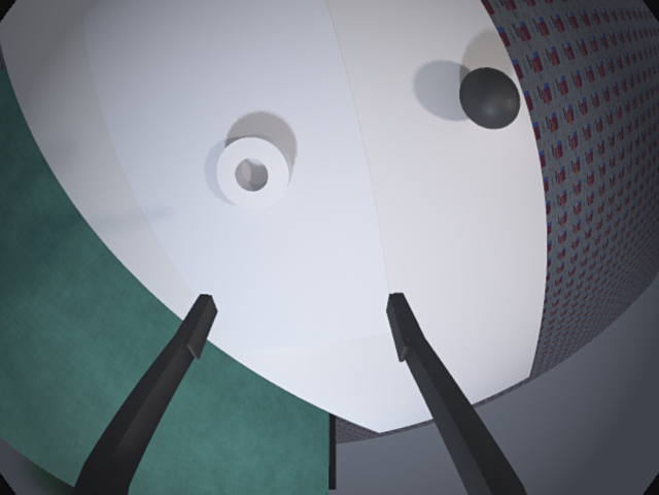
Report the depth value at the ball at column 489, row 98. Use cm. The ball at column 489, row 98 sits about 13.7 centimeters away.
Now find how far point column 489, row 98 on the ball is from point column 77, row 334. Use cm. Around 71.9 centimeters.
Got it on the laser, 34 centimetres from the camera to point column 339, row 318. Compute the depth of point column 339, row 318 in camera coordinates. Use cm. The stated value is 34 centimeters.
